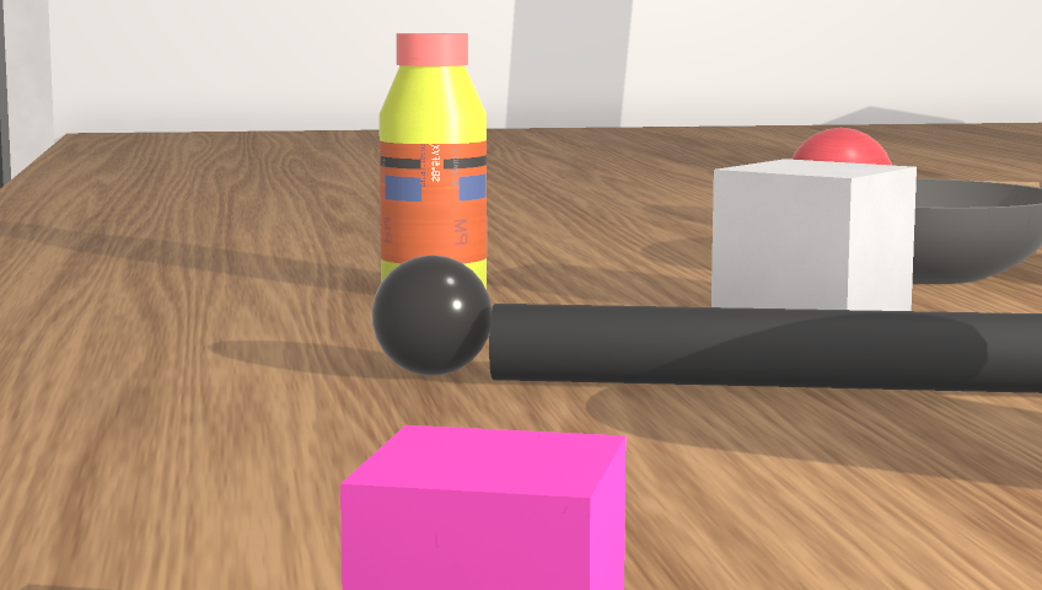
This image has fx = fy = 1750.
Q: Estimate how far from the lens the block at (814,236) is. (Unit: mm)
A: 656 millimetres.
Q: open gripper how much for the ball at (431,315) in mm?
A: 38 millimetres.
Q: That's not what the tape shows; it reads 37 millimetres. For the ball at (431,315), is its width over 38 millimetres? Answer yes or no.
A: No.
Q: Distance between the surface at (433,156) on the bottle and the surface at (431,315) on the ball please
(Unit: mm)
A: 164 millimetres.
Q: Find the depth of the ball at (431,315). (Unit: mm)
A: 539 millimetres.
